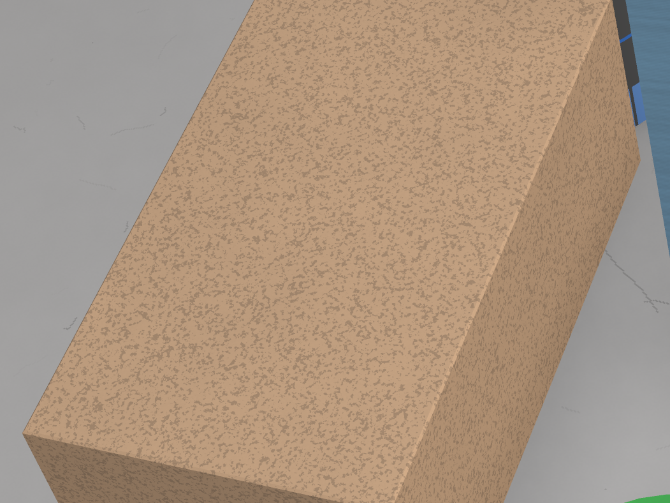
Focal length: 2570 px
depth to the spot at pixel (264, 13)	931 mm
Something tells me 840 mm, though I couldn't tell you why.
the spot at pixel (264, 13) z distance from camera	931 mm
